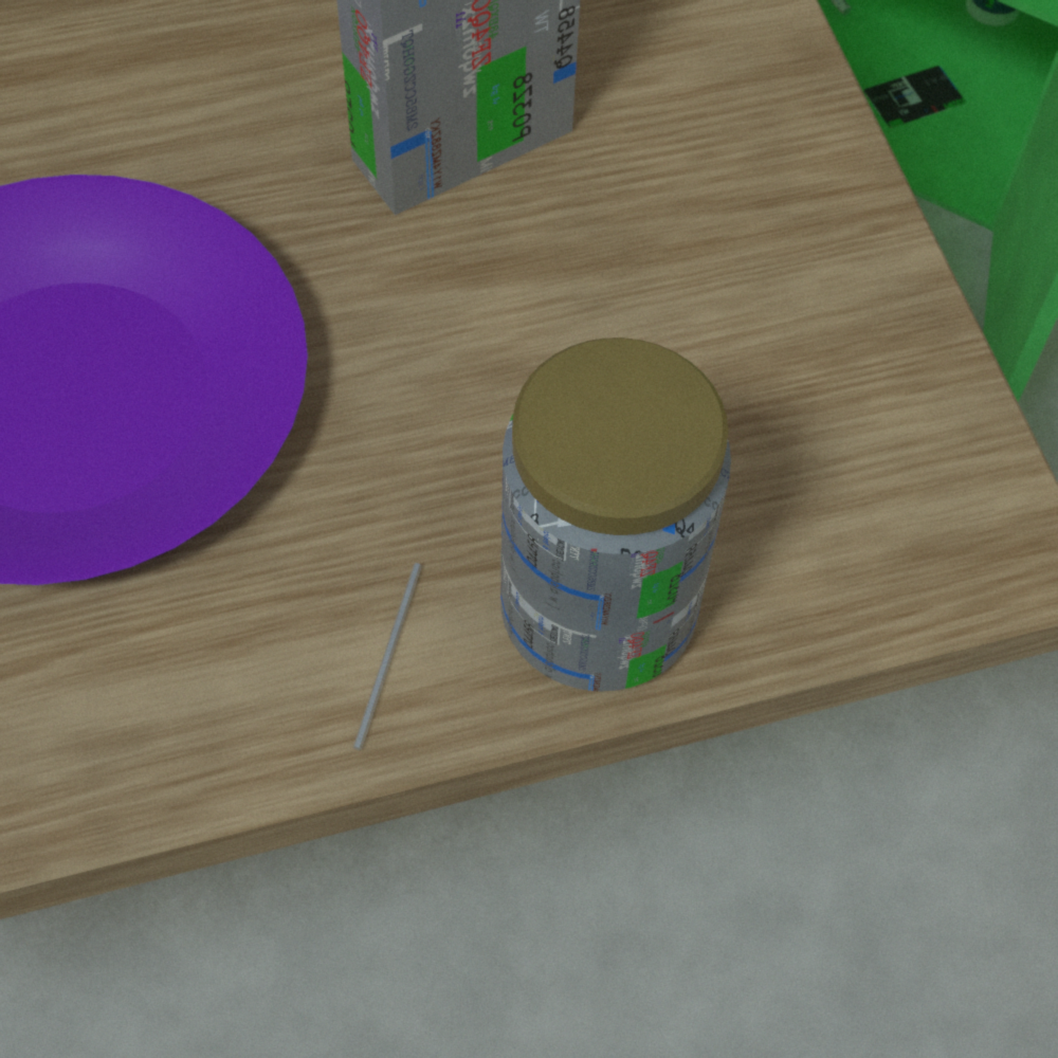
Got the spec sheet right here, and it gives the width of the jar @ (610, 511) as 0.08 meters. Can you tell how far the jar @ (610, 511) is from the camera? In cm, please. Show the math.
Actual span = 8.0 cm (given)
Edge pixels: (501, 511), (719, 516)
Span in pixels = √((719 - 501)² + (516 - 511)²) = 218 px
Focal length ≈ 1770 px
Depth = focal length · actual span / span in pixels = 1770 · 8.0 / 218 = 65.0 cm
